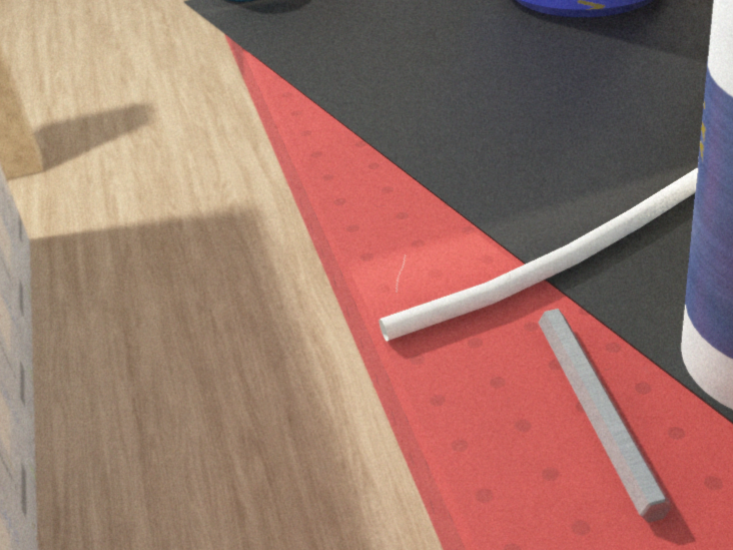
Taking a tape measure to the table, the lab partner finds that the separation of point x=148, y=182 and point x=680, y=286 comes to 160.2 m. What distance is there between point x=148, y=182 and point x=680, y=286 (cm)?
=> I think there's been a mix-up: it looks like 160.2 cm, not 160.2 m.
